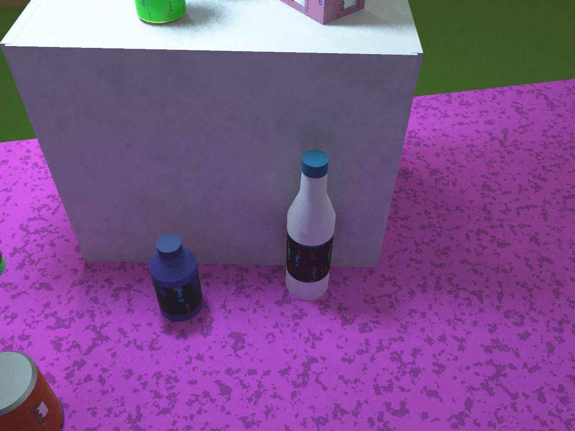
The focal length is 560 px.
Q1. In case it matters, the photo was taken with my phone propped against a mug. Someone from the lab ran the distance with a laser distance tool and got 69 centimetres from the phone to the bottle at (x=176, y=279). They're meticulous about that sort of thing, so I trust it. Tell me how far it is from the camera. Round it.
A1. The camera is 69 centimetres from the bottle at (x=176, y=279).

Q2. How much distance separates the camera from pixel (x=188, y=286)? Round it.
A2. It's 71 centimetres away.

